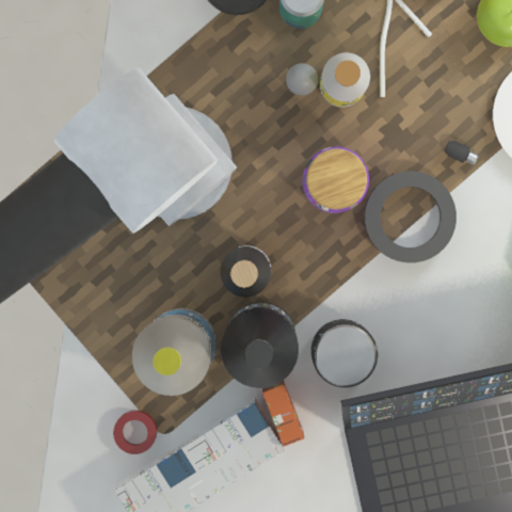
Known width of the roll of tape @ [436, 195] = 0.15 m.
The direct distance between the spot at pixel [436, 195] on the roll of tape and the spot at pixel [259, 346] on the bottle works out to 0.52 m.
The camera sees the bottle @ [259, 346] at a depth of 2.48 m.
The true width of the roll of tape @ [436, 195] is 0.15 m.
